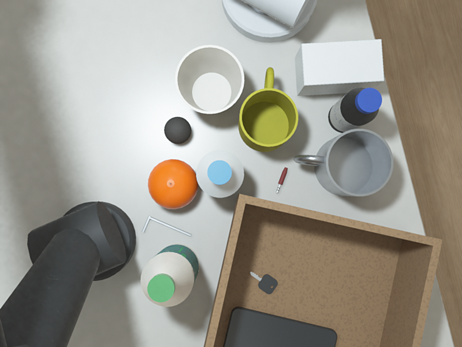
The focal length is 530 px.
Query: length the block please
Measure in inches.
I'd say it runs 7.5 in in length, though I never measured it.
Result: 4.7
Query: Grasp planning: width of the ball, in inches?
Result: 1.5
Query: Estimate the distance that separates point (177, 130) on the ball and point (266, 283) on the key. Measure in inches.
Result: 10.1
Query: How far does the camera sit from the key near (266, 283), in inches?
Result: 30.3
